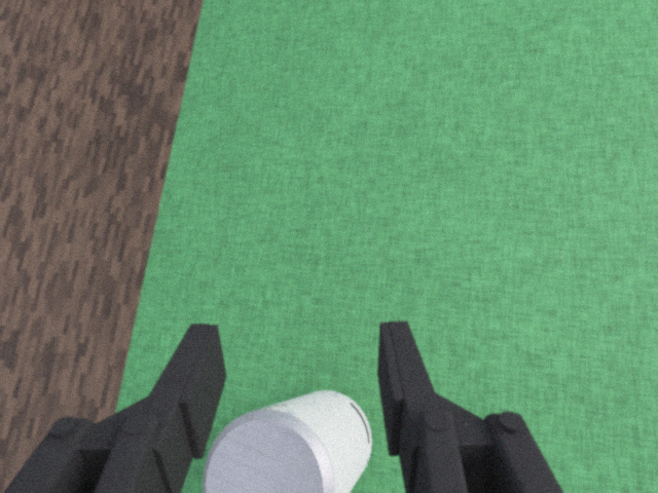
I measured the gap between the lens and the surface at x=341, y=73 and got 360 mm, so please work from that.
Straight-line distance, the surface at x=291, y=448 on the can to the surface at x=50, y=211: 1494 mm.
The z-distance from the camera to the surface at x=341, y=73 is 360 mm.
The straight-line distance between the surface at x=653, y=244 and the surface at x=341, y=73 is 264 mm.
